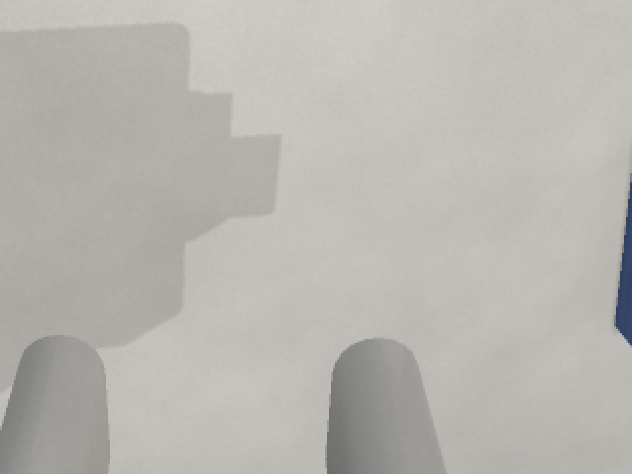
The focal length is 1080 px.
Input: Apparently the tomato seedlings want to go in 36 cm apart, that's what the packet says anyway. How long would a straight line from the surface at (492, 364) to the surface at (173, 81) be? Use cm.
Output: 12.5 cm.
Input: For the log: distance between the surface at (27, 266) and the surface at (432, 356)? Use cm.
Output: 10.8 cm.
